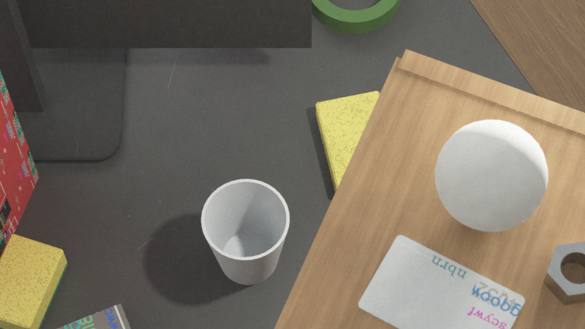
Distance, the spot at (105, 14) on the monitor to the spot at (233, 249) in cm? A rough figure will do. 27 cm
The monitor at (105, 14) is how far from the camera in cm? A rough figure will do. 146 cm
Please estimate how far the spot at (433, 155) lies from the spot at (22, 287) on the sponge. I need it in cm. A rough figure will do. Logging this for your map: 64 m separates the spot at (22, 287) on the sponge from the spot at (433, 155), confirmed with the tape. 64 m can't be right. It looks like about 64 cm.
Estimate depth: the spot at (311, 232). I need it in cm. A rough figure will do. 154 cm
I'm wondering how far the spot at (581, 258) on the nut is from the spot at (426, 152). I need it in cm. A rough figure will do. 12 cm
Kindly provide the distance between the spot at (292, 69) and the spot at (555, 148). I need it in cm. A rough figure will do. 69 cm
